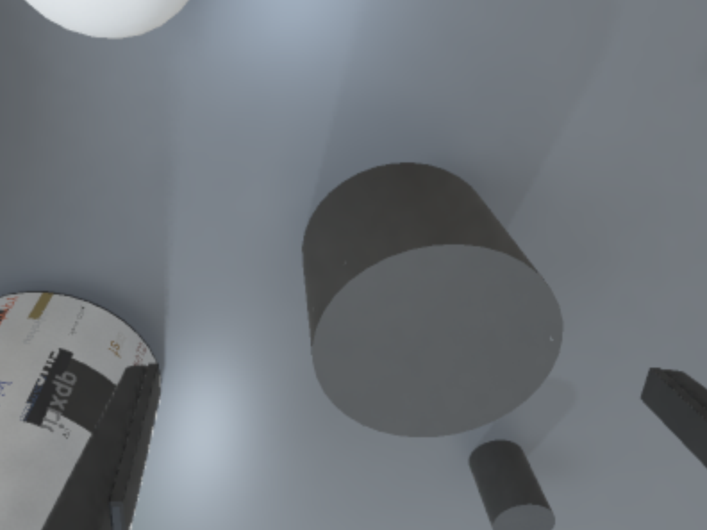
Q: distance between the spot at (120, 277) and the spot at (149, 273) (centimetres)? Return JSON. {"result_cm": 0.9}
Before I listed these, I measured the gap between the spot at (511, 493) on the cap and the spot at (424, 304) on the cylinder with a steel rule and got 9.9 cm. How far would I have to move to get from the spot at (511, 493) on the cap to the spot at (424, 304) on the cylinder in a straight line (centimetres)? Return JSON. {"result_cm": 9.9}
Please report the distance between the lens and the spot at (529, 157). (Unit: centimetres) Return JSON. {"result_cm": 15.4}
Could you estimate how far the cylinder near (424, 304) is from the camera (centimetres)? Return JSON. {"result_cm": 12.1}
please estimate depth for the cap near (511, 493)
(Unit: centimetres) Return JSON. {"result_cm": 19.3}
